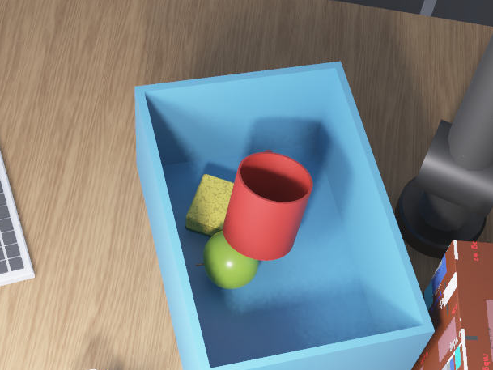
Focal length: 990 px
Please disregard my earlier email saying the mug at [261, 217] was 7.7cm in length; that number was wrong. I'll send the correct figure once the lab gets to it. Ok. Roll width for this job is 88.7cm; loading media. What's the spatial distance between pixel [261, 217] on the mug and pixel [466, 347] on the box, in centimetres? 28.8cm
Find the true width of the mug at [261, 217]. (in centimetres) 8.7cm
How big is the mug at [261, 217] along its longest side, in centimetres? 13.1cm
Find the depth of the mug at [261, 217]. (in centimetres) 115.4cm
